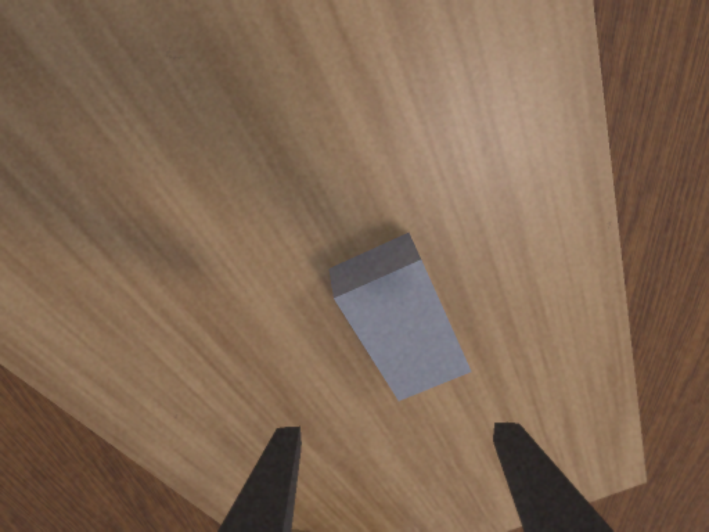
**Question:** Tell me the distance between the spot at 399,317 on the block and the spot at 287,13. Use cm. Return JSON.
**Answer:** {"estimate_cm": 9.7}

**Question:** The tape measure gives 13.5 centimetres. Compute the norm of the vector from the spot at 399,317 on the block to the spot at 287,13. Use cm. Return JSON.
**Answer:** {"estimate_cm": 13.5}

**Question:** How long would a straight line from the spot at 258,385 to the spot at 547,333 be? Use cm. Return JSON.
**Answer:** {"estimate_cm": 17.2}

